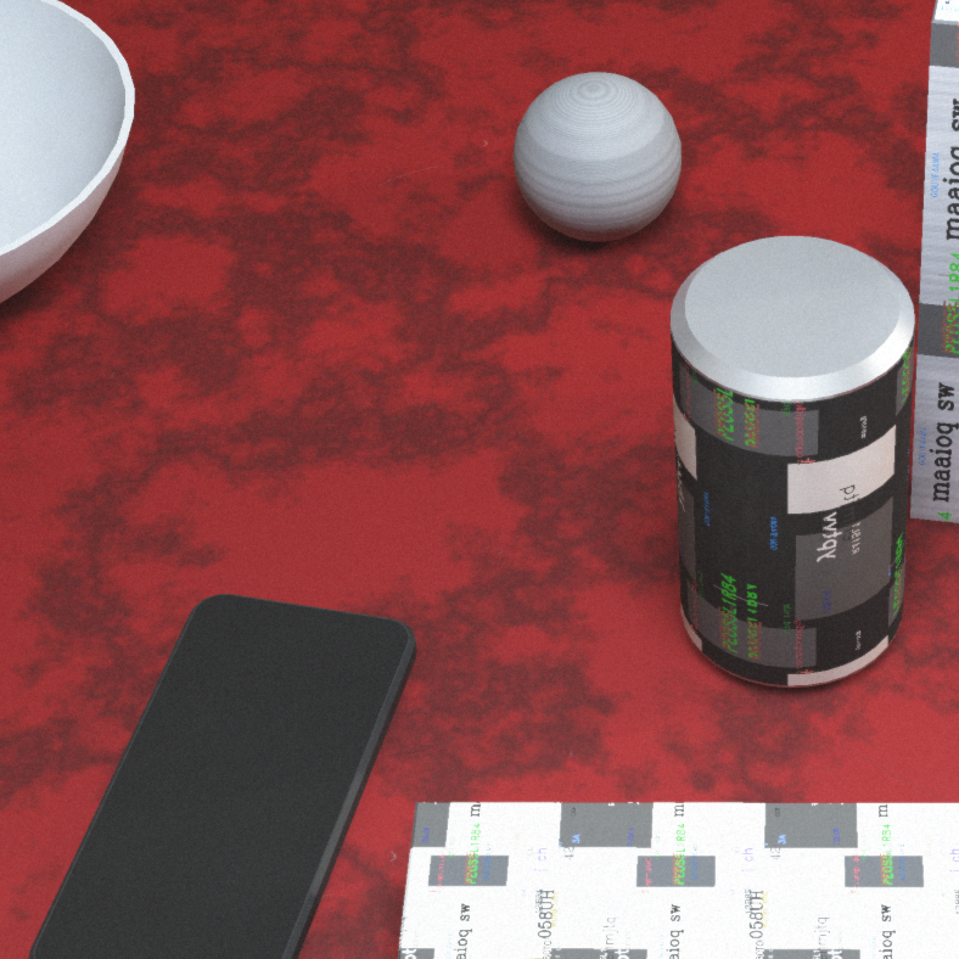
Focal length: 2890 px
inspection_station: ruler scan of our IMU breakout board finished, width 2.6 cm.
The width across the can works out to 6.4 cm.
